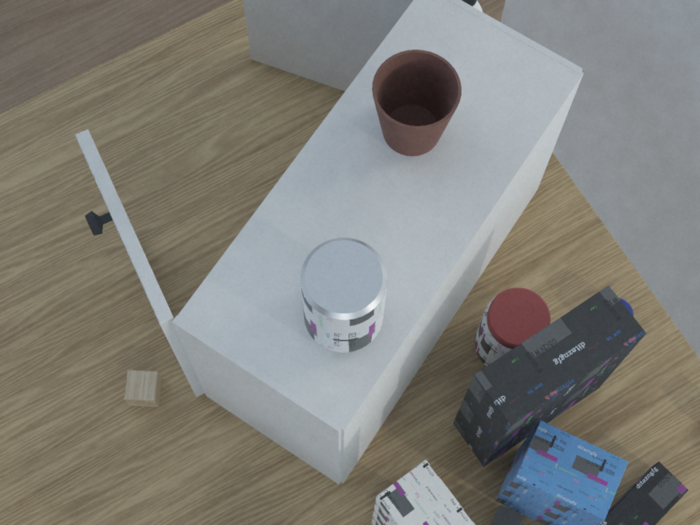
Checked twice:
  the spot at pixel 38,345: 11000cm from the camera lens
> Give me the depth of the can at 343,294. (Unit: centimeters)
97cm
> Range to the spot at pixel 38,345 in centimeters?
It looks closer to 137cm, so I'd double-check that 11000cm.
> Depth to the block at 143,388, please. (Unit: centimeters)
131.8cm
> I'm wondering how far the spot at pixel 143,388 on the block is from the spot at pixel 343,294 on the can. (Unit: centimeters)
43.4cm
